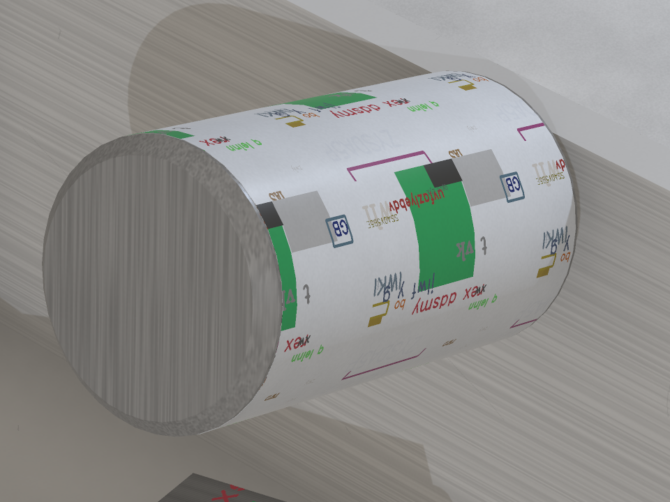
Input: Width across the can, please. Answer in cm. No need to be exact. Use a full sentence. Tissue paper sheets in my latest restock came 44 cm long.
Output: For the can, the width is 6 cm.
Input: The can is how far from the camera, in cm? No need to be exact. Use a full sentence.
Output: The camera is separated from the can by 79 cm.
